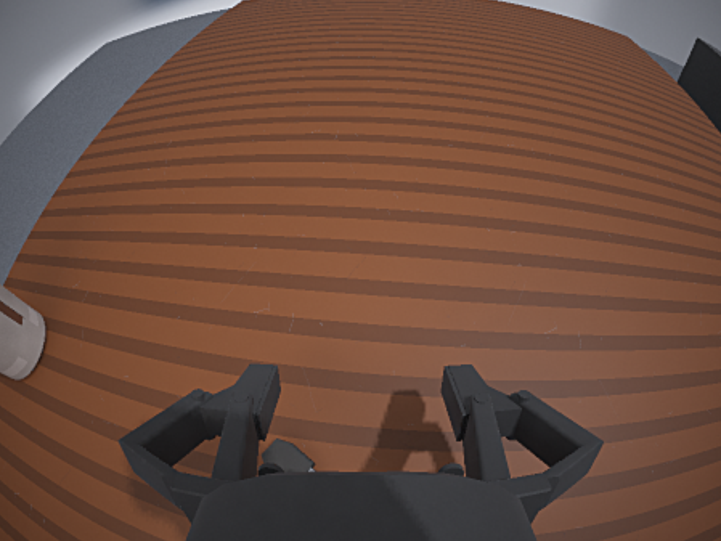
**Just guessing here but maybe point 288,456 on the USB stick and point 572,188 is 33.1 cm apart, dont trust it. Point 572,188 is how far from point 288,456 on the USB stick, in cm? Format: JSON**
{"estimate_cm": 25}

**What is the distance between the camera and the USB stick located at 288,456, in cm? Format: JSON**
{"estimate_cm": 13.5}

